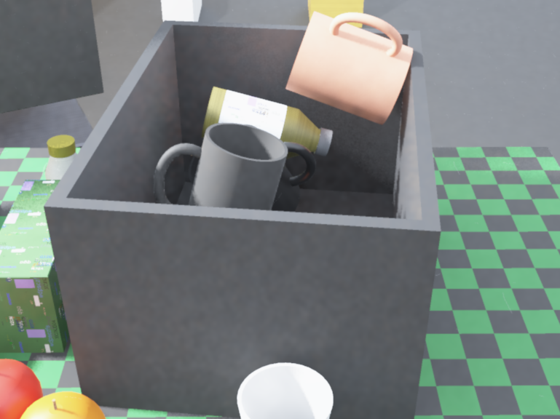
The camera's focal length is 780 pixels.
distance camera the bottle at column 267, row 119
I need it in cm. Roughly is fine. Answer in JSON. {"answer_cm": 84}
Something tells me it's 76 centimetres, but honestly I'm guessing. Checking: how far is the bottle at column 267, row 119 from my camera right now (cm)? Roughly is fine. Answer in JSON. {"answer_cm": 84}
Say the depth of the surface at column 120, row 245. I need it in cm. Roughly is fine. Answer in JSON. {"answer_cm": 61}
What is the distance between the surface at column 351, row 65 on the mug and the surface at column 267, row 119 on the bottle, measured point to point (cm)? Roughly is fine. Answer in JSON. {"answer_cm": 11}
